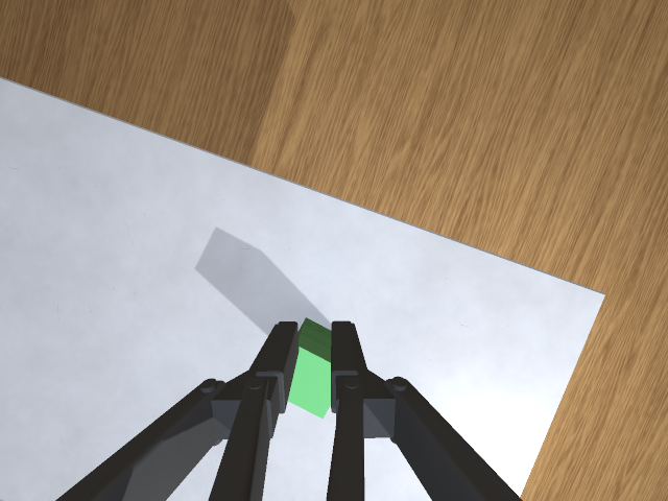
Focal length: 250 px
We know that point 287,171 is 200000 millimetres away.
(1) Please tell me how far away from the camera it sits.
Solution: Roughly 973 millimetres. The 200000 millimetres figure must have the wrong number or unit.
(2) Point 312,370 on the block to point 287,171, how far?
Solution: Around 890 millimetres, point to point.
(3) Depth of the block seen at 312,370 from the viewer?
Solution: It's 196 millimetres away.
